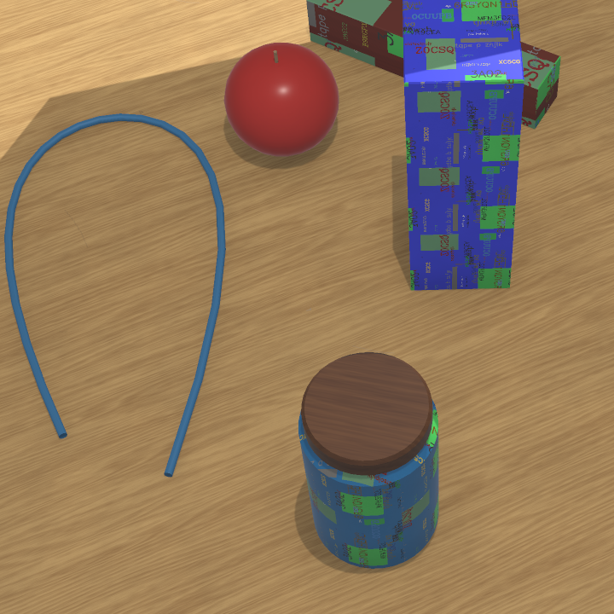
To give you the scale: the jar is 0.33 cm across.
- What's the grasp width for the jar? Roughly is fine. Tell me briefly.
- I think there's been a mix-up: it looks like 8 cm, not 0.33 cm.
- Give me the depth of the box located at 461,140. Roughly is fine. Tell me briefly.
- Approximately 83 cm.
